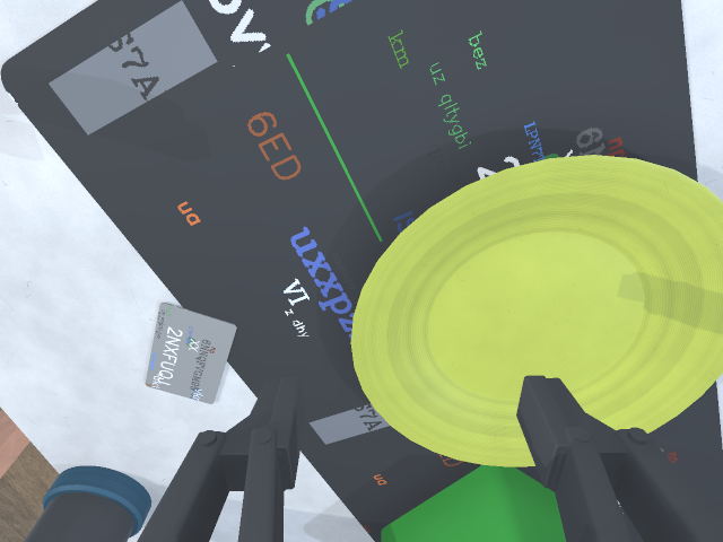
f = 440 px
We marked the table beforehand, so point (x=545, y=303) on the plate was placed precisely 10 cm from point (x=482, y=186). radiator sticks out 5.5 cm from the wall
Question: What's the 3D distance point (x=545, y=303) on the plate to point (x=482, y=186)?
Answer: 10 cm

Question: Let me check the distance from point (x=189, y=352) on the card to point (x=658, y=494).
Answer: Roughly 28.1 cm

